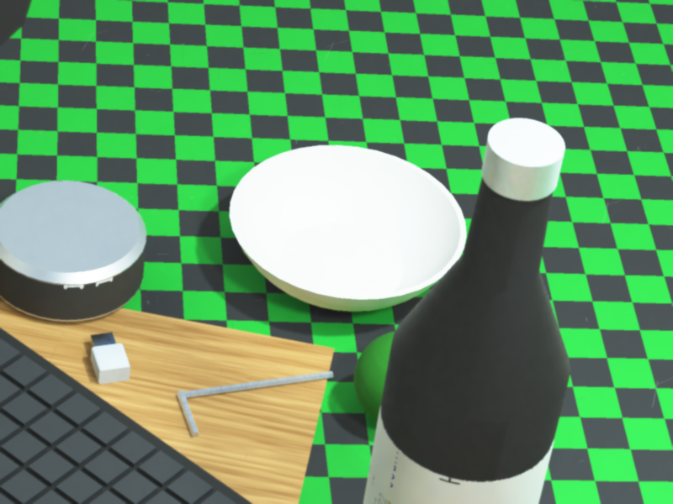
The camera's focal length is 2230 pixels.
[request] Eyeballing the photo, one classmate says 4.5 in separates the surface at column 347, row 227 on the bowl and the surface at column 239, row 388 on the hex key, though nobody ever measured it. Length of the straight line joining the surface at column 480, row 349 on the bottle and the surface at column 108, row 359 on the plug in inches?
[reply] about 12.5 in
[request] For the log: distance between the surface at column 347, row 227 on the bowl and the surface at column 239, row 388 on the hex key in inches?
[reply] about 5.9 in
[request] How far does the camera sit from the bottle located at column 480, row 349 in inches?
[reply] about 35.5 in
